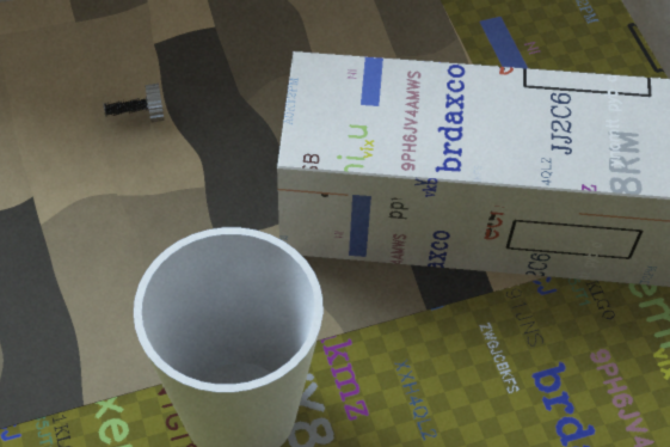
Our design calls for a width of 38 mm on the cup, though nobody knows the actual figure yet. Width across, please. 68 mm
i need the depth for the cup 520 mm
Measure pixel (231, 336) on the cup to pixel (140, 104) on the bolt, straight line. 150 mm
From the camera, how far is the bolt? 604 mm
